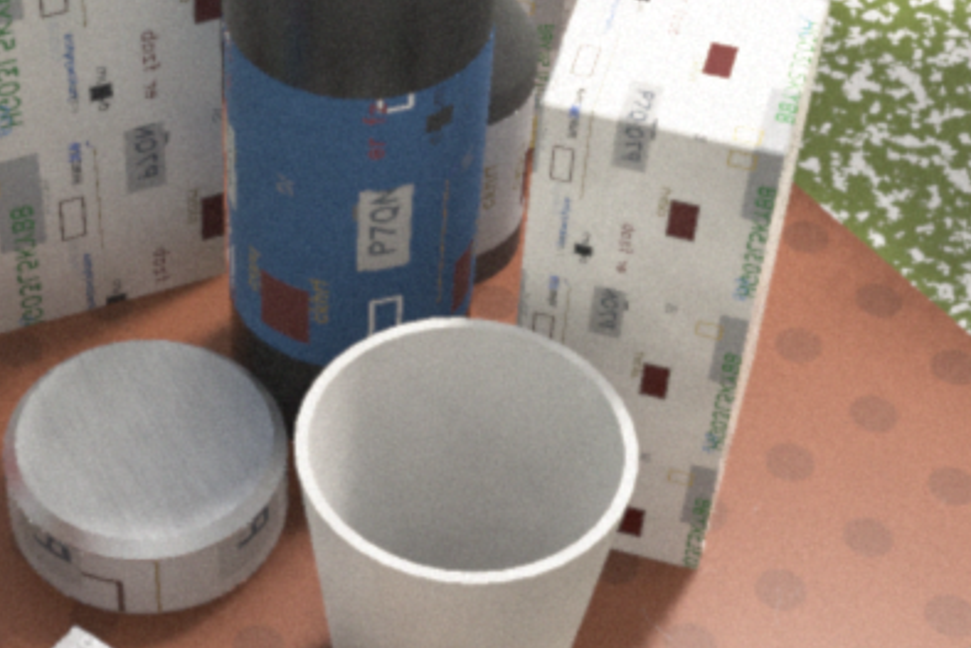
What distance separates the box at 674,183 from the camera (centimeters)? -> 63.3
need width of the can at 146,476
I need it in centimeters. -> 8.2
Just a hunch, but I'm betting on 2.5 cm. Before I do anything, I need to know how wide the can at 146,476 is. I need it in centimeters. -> 8.2
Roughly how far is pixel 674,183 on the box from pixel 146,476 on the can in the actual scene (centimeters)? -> 18.5
